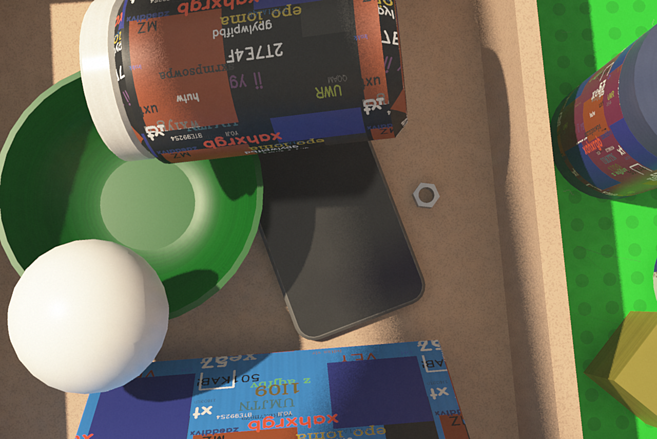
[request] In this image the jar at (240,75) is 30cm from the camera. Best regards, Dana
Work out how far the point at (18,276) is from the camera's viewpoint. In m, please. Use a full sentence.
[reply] The z-distance from the camera to the point at (18,276) is 0.417 m.
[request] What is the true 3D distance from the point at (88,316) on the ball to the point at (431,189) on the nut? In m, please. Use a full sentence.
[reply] Between the point at (88,316) on the ball and the point at (431,189) on the nut, the distance is 0.2 m.
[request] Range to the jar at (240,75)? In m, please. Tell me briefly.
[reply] The jar at (240,75) sits 0.3 m from the camera.
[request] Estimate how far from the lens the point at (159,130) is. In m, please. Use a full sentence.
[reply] Measured from the camera, the point at (159,130) is 0.315 m away.
